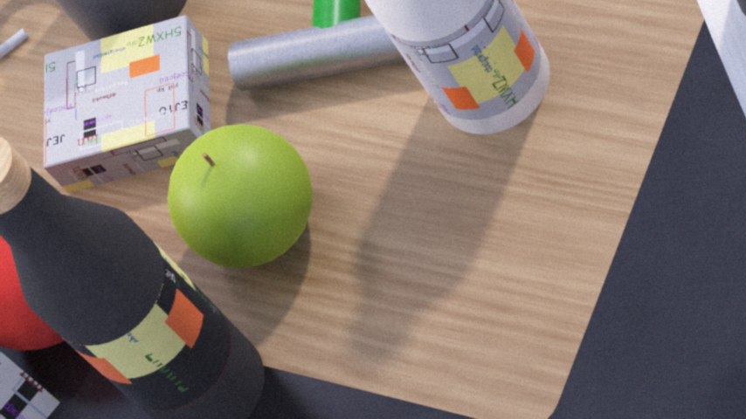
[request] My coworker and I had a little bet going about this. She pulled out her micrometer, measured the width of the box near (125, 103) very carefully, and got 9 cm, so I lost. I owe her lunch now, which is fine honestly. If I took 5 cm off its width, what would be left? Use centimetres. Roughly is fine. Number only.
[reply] 4
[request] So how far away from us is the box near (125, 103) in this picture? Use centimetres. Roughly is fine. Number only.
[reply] 128
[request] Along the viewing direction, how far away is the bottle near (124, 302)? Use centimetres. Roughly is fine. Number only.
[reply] 108
